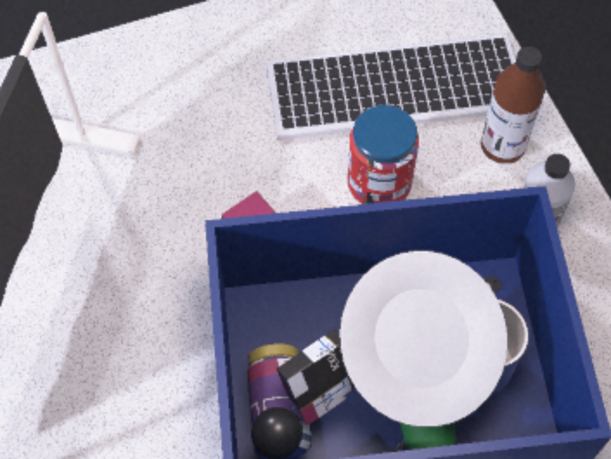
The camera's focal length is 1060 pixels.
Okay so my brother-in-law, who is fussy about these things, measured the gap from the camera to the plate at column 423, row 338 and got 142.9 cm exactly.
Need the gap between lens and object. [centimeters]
142.9
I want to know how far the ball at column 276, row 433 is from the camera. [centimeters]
136.4
